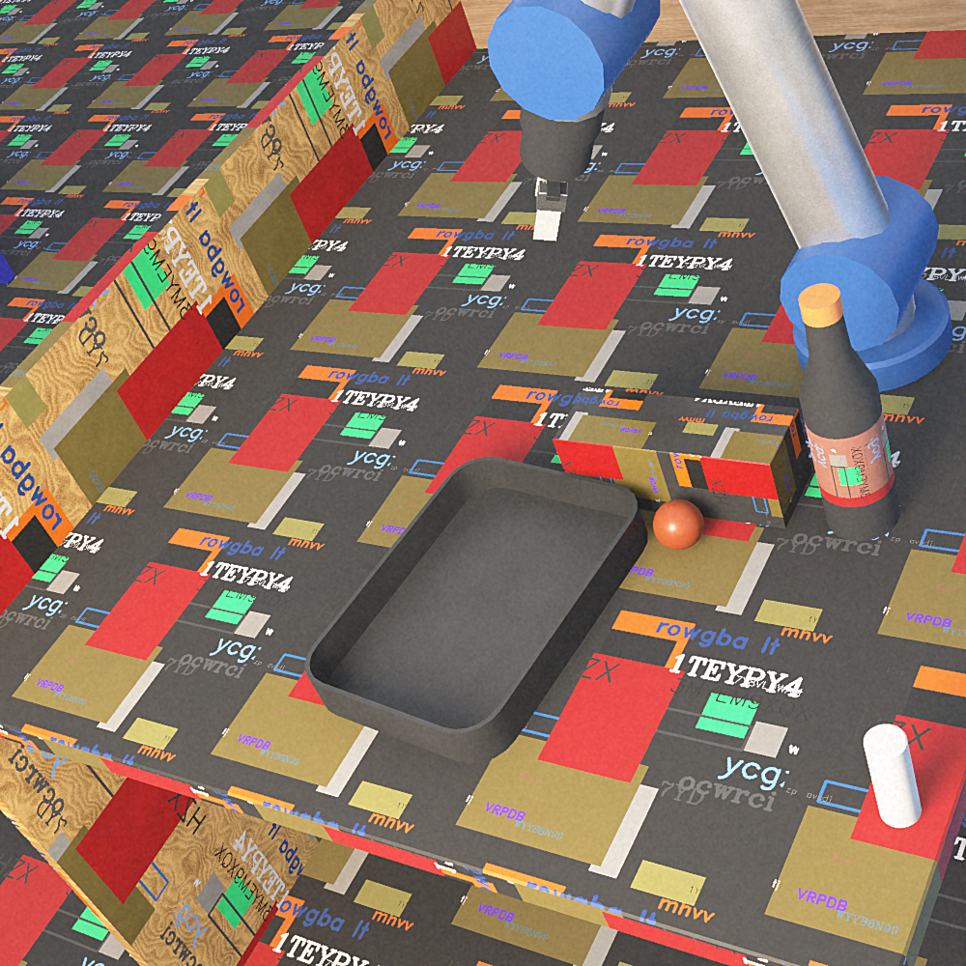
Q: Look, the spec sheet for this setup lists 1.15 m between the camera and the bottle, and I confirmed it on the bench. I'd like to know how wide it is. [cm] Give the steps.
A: Distance = 115.0 cm (given)
Edge pixels: (804, 419), (881, 404)
Apparent span = sqrt((881 - 804)^2 + (419 - 404)^2) = 78 px
Focal length ≈ 1500 px
Physical span = distance * apparent span / focal length = 115.0 * 78 / 1500 = 6.0 cm
